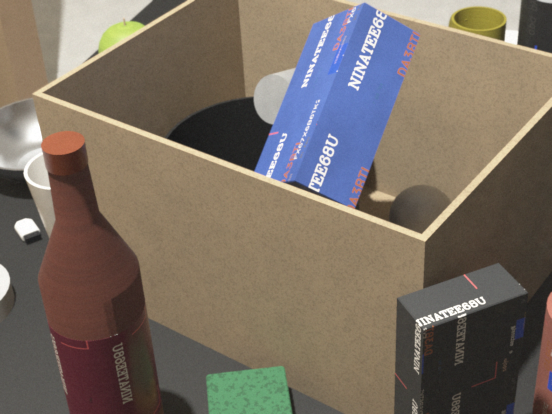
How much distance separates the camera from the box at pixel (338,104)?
The camera is separated from the box at pixel (338,104) by 87.1 centimeters.
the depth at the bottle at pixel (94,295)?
Seen from the camera, the bottle at pixel (94,295) lies at a depth of 76.4 centimeters.
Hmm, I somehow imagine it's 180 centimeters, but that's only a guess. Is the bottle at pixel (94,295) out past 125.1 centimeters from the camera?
No.
